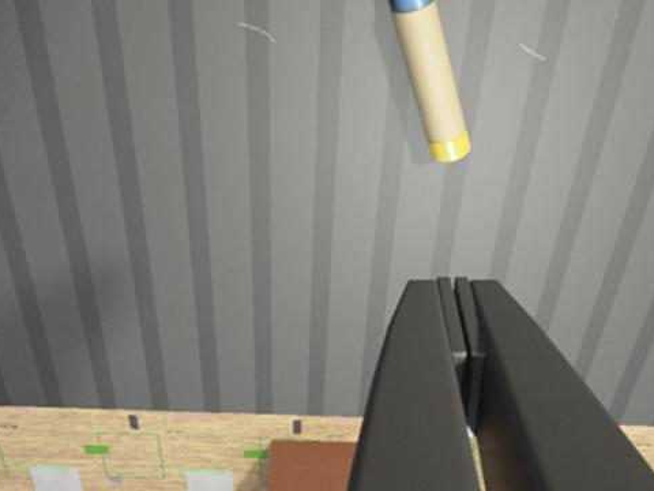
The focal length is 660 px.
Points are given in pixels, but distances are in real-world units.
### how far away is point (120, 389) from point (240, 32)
0.219 meters

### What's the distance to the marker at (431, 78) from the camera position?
0.261 meters

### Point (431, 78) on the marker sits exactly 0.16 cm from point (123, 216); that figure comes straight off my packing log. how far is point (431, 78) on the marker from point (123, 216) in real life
About 0.158 meters, going by the photo. Is 0.16 cm a typo?

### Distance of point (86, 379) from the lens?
0.38 meters

